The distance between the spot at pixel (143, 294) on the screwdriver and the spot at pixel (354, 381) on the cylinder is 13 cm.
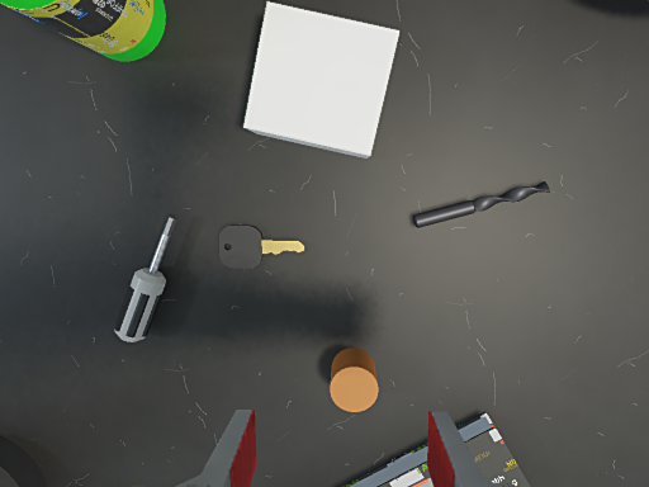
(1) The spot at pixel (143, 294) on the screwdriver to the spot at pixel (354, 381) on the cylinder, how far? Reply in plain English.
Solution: According to the information above, 13 cm.
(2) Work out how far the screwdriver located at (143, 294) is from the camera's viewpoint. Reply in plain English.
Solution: The camera is 24.9 cm from the screwdriver located at (143, 294).
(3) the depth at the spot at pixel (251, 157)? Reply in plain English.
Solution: 25.4 cm.
